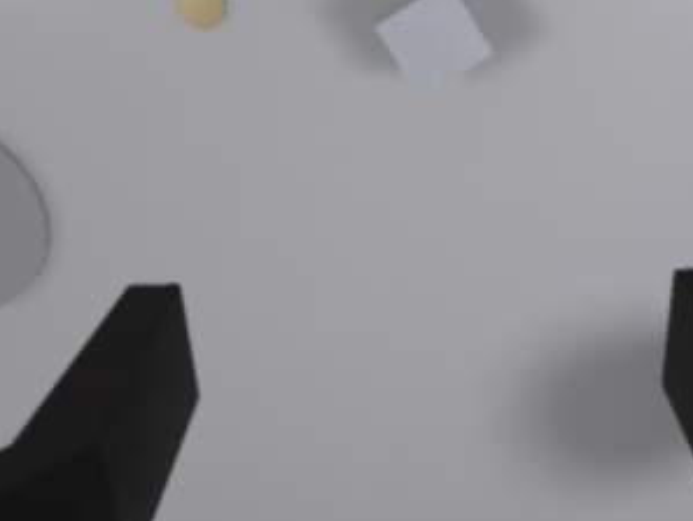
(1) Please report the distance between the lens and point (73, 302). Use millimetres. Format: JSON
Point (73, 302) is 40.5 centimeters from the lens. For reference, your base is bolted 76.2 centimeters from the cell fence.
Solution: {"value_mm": 405}
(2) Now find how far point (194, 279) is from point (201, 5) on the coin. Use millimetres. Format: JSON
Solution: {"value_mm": 137}
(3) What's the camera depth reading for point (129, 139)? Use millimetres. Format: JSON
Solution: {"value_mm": 357}
